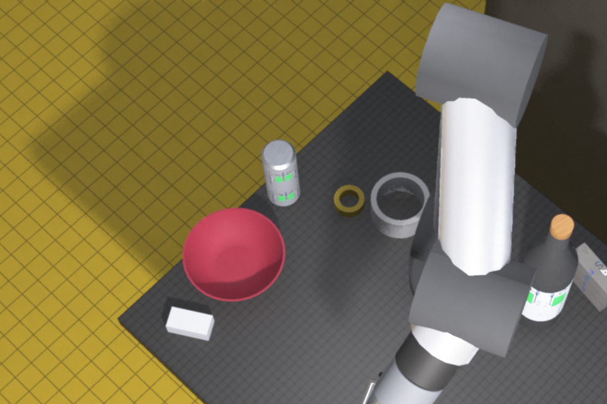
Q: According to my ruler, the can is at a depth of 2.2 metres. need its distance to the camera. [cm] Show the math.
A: Depth ≈ 220.0 cm, as given
There's nothing to calculate: the depth is 220.0 cm.
